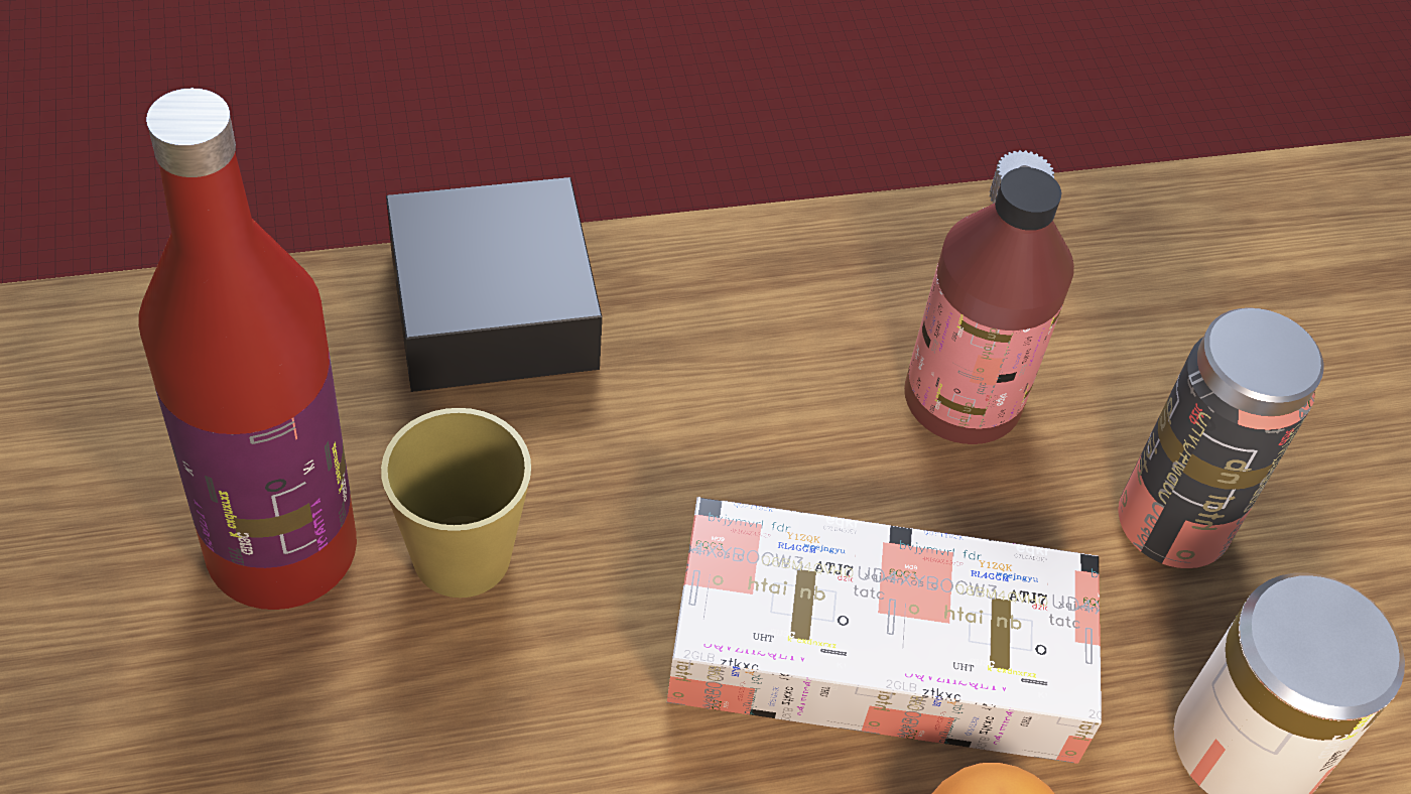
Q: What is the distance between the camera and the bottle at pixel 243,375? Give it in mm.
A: 724 millimeters
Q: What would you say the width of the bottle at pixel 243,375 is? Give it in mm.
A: 74 millimeters
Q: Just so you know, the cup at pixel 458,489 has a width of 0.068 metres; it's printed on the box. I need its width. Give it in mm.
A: 68 millimeters
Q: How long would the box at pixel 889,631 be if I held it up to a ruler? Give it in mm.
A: 202 millimeters
